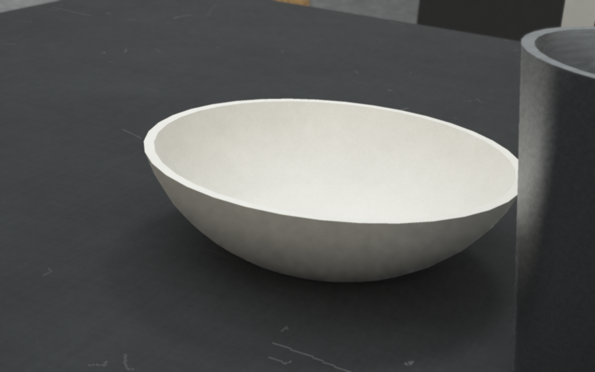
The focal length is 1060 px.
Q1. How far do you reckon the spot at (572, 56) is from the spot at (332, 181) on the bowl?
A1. 12.5 cm

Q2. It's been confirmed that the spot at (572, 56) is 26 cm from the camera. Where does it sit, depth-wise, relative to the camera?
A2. 26 cm

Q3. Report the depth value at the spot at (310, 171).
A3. 37 cm

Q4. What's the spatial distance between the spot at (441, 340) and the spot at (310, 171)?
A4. 10.5 cm

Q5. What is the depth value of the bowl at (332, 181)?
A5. 36.8 cm

